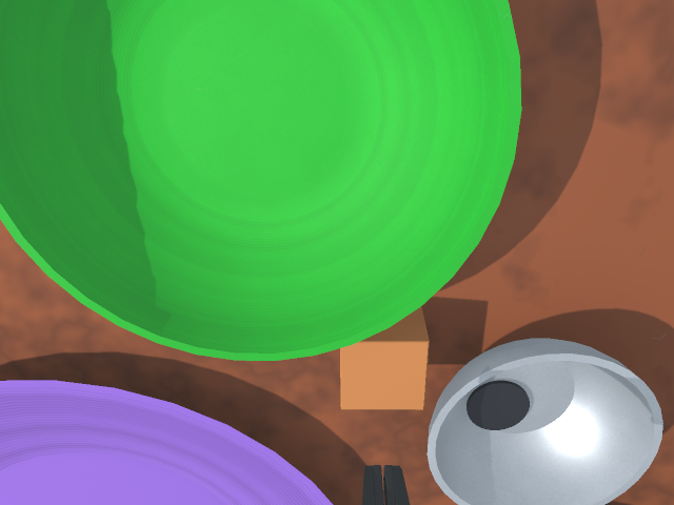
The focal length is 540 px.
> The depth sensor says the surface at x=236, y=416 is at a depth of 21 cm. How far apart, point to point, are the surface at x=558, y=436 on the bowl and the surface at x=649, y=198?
9.4 cm
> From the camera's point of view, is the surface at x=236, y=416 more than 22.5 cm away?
no
